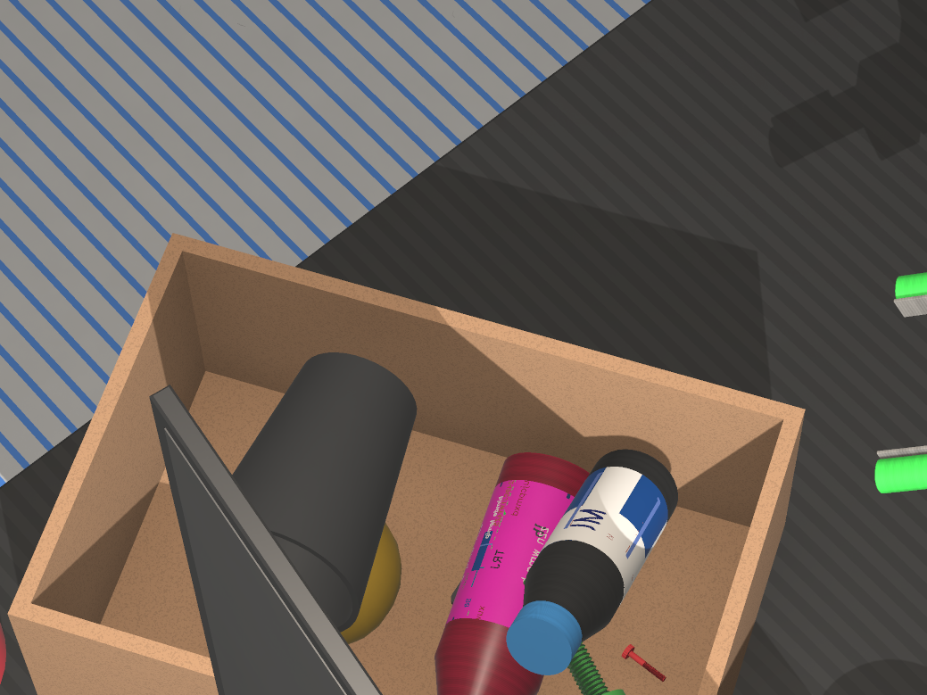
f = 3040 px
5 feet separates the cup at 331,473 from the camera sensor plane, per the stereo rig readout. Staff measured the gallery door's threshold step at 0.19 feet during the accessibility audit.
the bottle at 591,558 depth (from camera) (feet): 5
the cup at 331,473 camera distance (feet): 5
